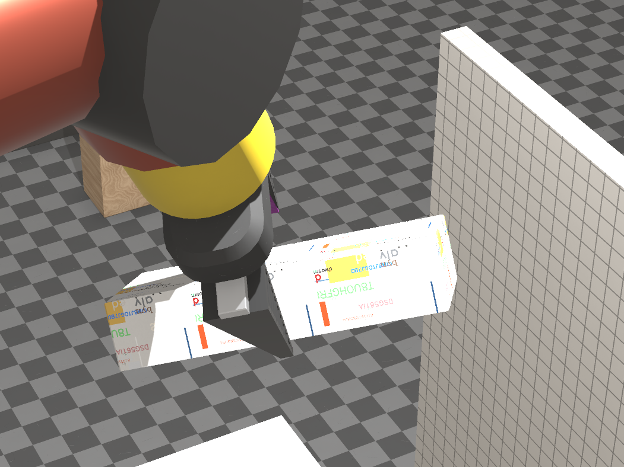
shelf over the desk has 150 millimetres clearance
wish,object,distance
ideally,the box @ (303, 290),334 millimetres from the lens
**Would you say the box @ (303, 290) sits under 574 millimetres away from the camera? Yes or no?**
no

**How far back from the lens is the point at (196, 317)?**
859 millimetres

